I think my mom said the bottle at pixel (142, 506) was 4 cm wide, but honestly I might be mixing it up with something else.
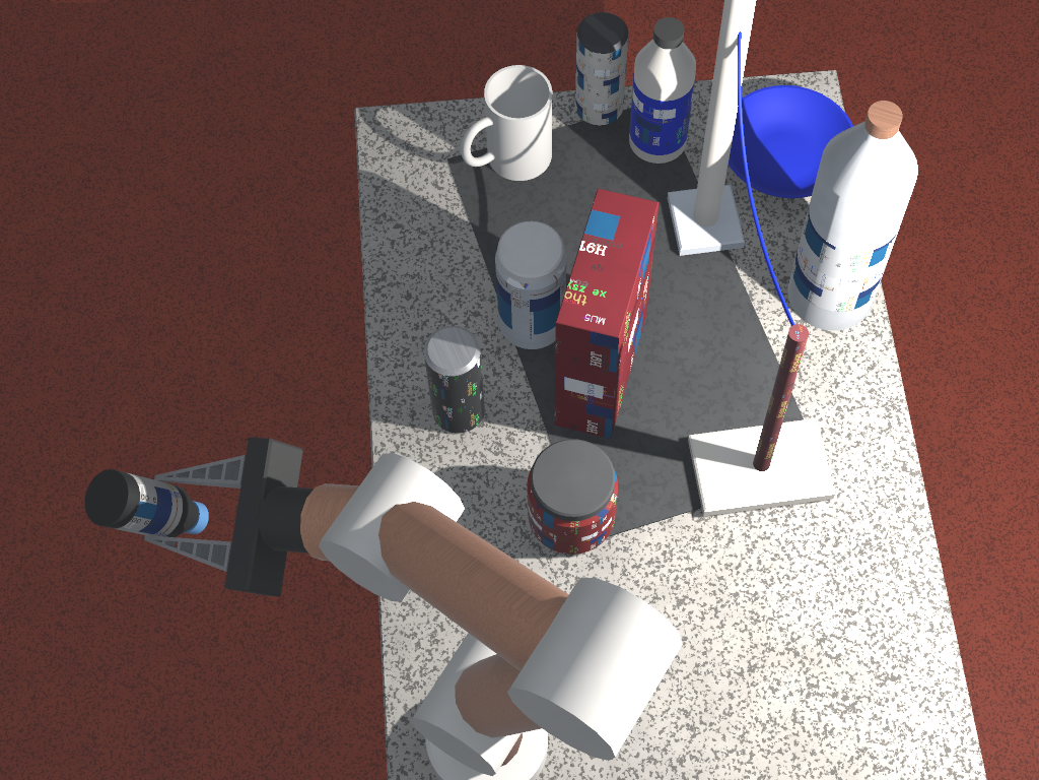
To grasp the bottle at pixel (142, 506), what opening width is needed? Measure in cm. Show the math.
Distance from the camera ≈ 145.5 cm
Endpoints: (140, 533), (153, 479)
Span in pixels = √((153 - 140)² + (533 - 479)²) = 56 px
Focal length ≈ 1650 px
Physical span = distance from the camera × span in pixels / focal length = 145.5 × 56 / 1650 = 4.9 cm
